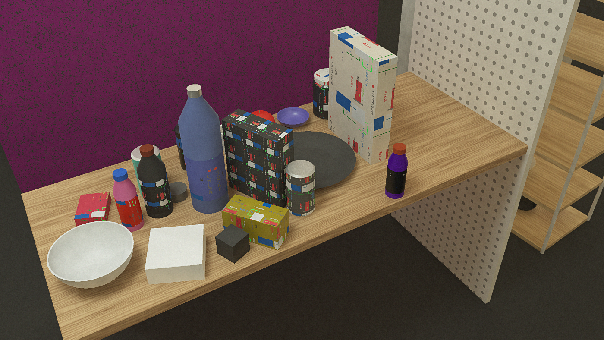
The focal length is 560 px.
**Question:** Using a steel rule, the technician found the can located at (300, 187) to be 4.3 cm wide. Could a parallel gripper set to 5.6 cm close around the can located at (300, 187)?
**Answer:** Yes

